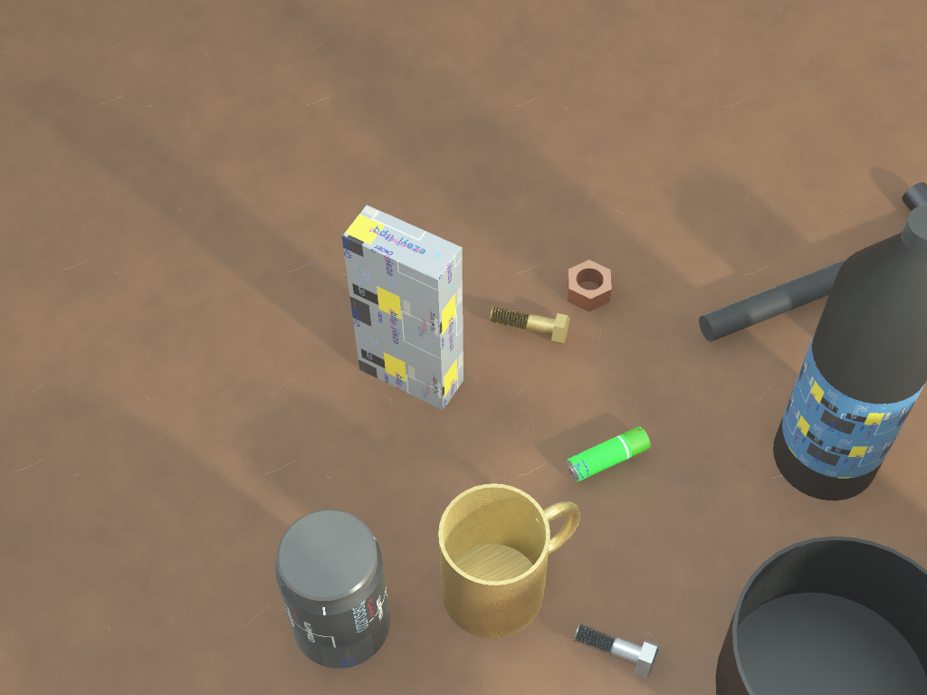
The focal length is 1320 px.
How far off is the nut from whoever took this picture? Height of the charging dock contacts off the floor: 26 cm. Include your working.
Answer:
Real span ~ 3.9 cm
Edge pixels: (568, 285), (610, 285)
Span in the image = 610 - 568 = 42 px
Depth = focal length * real span / span in the image = 1320 * 3.9 / 42 = 122.6 cm
